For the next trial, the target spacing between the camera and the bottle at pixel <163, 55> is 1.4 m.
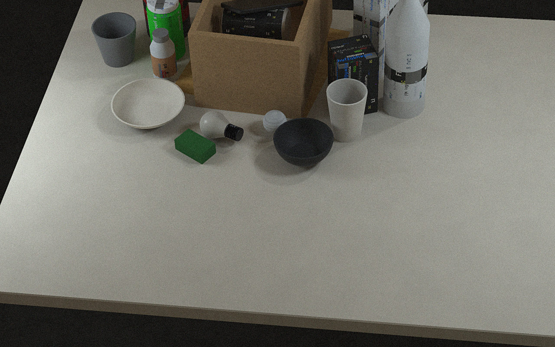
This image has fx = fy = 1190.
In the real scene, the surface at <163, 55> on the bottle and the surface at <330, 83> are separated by 0.31 m, point to point.
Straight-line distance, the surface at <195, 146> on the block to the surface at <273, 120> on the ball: 0.15 m.
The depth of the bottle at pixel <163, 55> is 2.2 m.
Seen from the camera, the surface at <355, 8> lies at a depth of 2.15 m.
